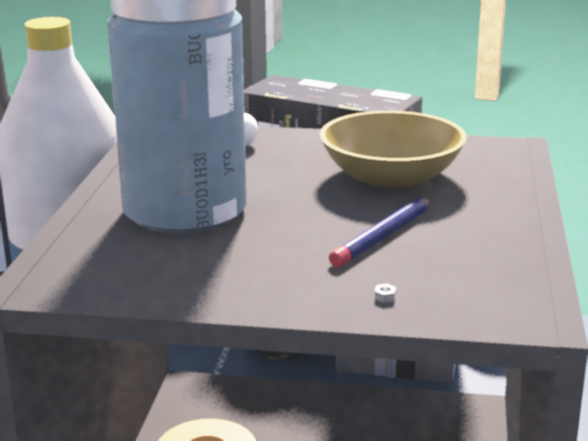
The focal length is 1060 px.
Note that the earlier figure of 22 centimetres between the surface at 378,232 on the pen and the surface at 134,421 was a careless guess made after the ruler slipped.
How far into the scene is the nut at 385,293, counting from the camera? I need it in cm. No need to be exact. Roughly 53 centimetres.
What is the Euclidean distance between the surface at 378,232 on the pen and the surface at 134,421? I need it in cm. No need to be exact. Roughly 29 centimetres.
